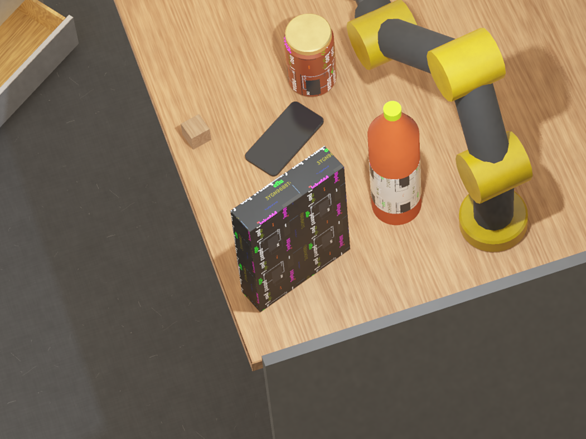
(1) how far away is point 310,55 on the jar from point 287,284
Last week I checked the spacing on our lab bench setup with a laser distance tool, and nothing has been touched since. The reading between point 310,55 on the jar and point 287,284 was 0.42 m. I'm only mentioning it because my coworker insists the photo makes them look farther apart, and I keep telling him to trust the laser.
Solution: Straight line: 0.42 m.
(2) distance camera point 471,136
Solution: 4.77 m from the camera.
